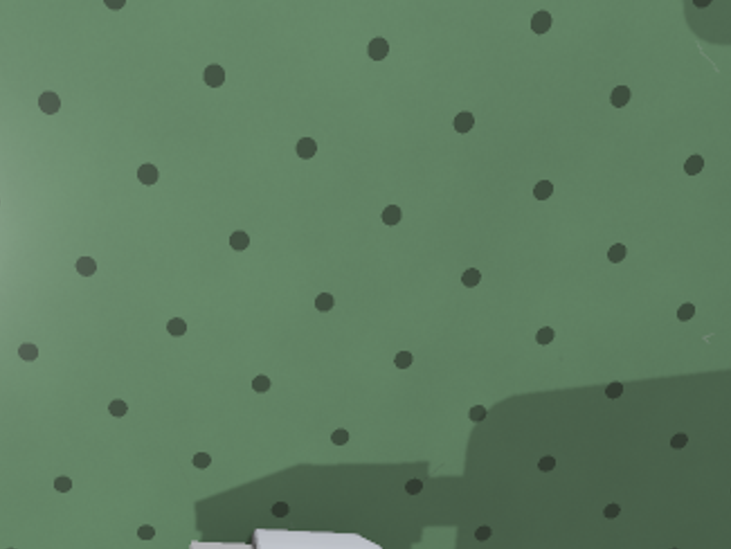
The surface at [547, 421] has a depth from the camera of 0.173 m.
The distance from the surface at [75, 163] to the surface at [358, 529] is 0.108 m.
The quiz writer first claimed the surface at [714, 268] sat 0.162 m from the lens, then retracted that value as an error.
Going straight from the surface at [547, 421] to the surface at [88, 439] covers 0.108 m.
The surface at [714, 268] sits 0.174 m from the camera.
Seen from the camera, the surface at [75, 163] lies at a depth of 0.134 m.
